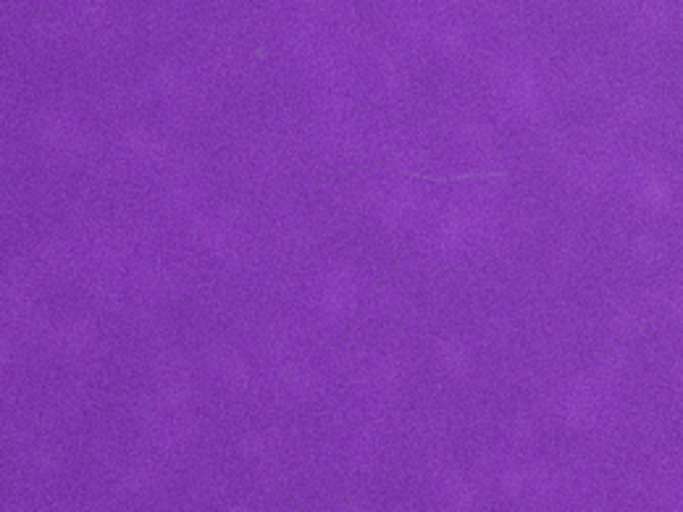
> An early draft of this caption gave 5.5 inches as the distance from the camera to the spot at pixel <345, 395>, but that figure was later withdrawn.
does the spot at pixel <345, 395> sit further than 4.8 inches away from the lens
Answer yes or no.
yes
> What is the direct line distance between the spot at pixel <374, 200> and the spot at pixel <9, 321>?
2.3 inches
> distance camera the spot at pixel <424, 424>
6.4 inches
